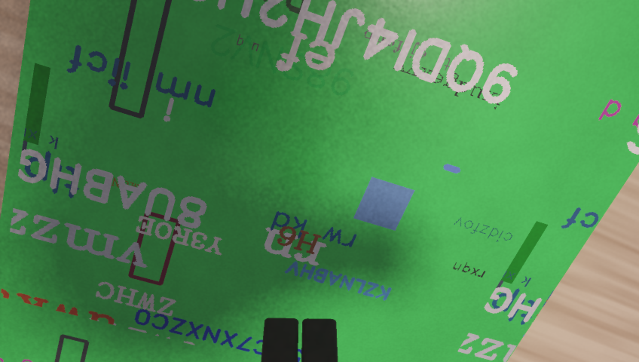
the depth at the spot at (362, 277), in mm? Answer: 179 mm
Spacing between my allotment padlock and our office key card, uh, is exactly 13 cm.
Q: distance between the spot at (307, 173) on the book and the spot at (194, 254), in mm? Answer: 41 mm
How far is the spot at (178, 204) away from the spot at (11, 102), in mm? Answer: 53 mm
